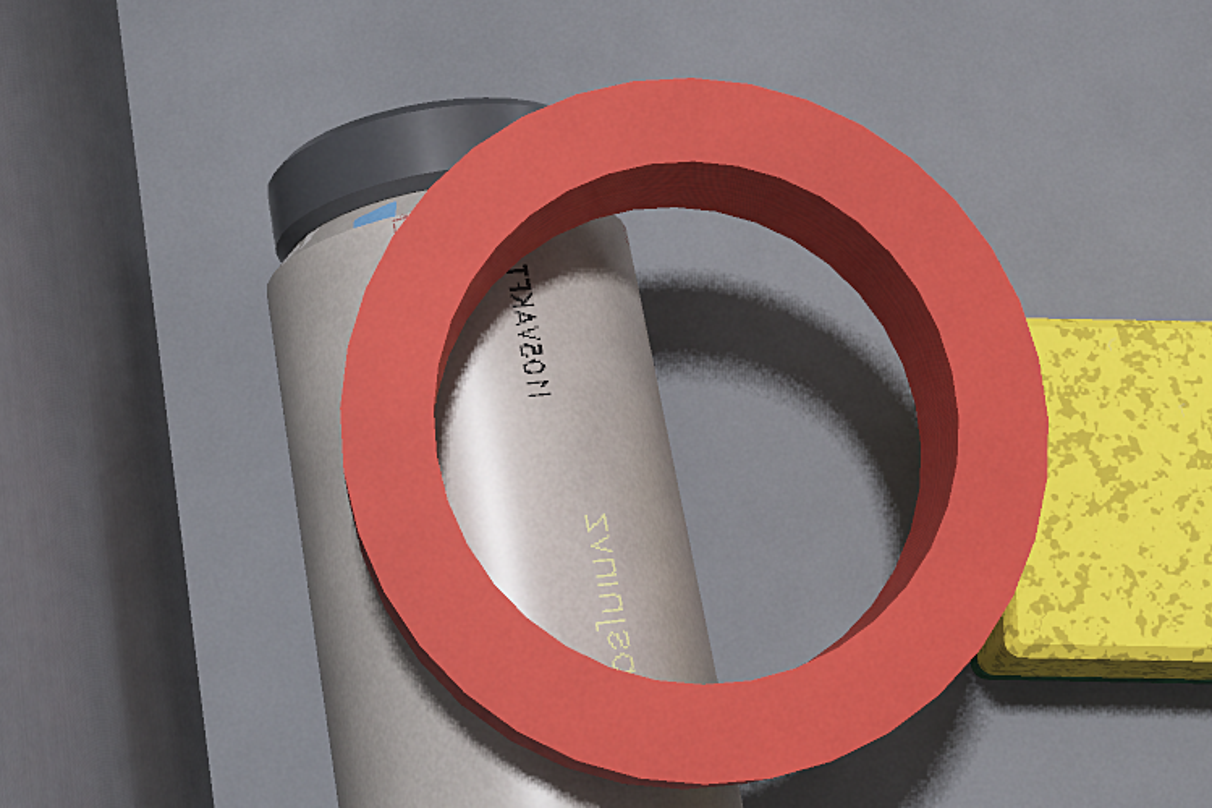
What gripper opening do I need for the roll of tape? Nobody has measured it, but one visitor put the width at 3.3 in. 4 in
